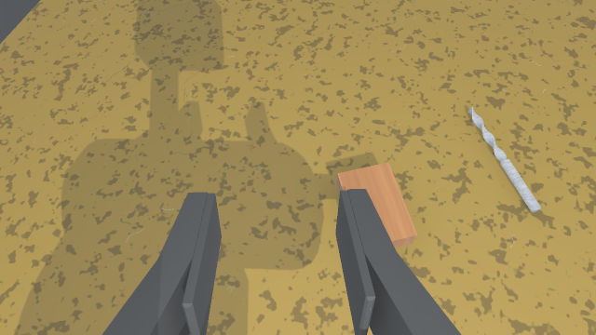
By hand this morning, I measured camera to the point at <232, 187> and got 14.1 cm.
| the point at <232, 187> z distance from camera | 14.1 cm |
